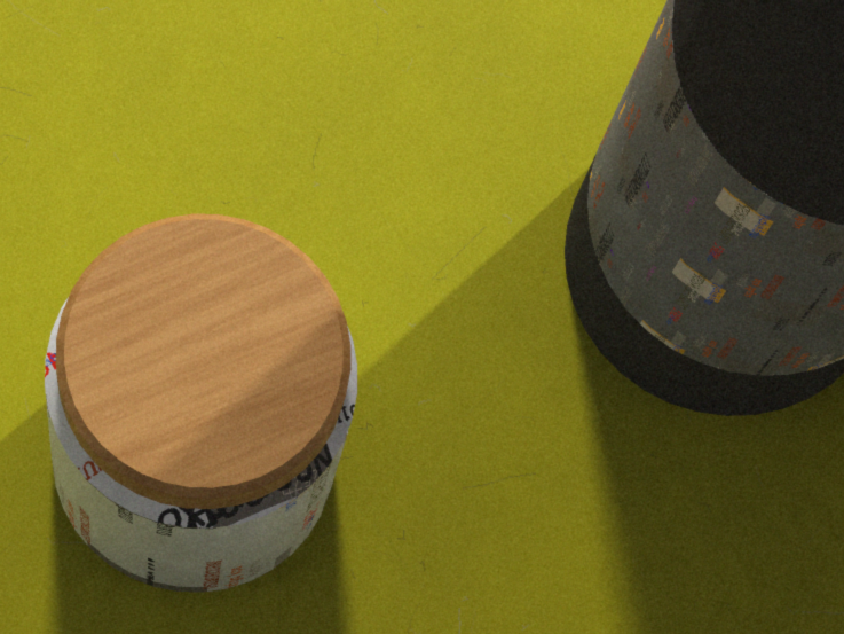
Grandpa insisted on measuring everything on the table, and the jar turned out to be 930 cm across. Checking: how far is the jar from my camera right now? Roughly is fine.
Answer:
Approximately 66 cm.
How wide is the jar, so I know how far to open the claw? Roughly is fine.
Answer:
It looks closer to 7 cm, so I'd double-check that 930 cm.
